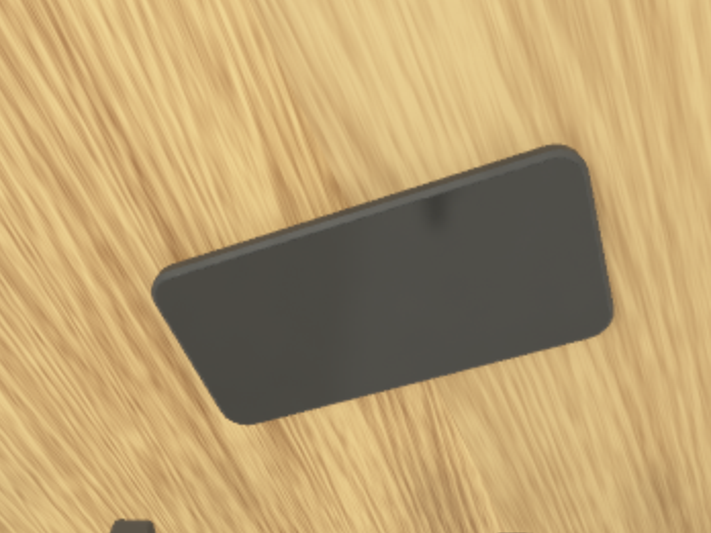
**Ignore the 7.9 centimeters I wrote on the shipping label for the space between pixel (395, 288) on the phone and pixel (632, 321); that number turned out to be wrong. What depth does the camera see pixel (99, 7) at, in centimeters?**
17.6 centimeters

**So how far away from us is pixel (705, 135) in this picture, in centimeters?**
18.6 centimeters

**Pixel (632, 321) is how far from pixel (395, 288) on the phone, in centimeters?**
8.4 centimeters

